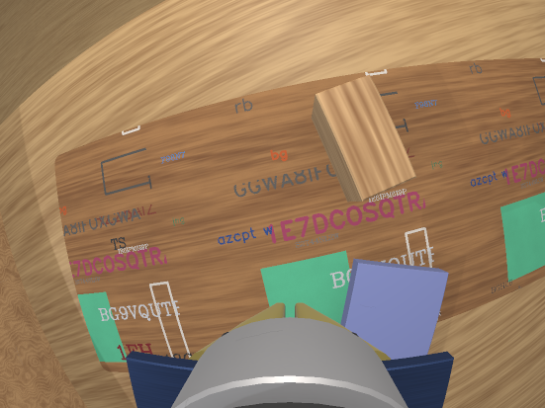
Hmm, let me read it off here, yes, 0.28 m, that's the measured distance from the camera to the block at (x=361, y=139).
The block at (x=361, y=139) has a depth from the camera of 0.28 m.
